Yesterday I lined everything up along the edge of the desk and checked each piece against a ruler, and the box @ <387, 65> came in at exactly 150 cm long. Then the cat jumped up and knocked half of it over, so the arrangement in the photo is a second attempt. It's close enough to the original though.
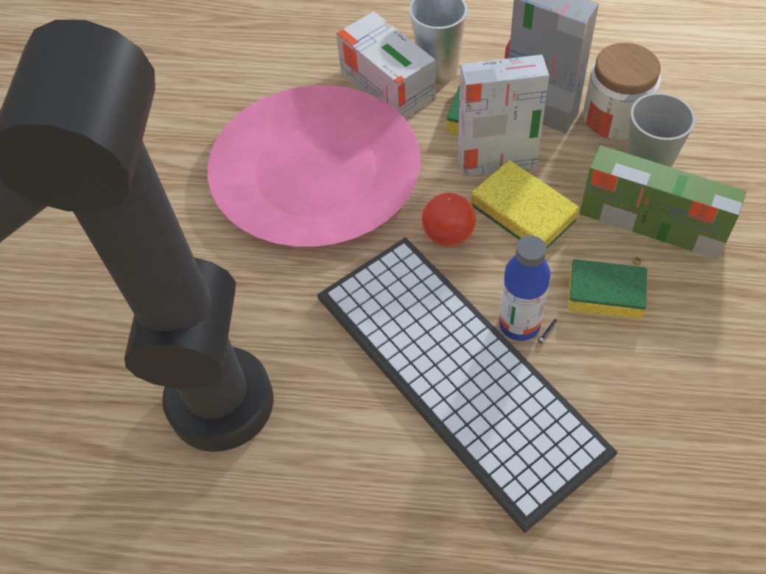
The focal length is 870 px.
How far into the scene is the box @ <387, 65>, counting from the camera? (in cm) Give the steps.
150 cm can't be right, so I'll go by the picture.
Physical size ≈ 15.1 cm
Edges: (341, 30), (431, 101)
Apparent size = √((431 - 341)² + (101 - 30)²) = 115 px
Depth = focal length × physical size / apparent size = 870 × 15.1 / 115 = 114.2 cm
